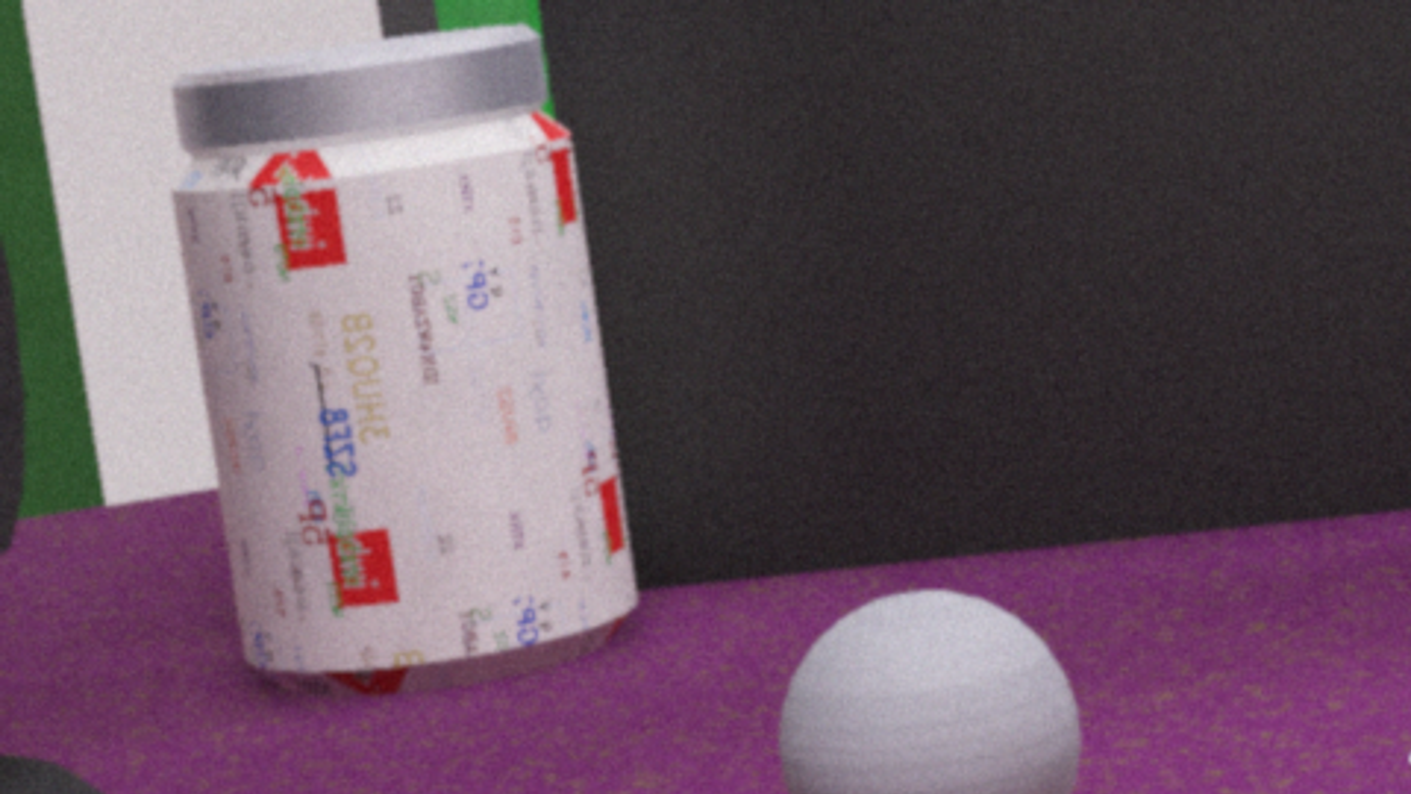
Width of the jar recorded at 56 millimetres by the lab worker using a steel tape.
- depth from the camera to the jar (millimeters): 628
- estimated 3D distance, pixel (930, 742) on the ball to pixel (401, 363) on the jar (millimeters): 187
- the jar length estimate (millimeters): 89
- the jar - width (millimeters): 56
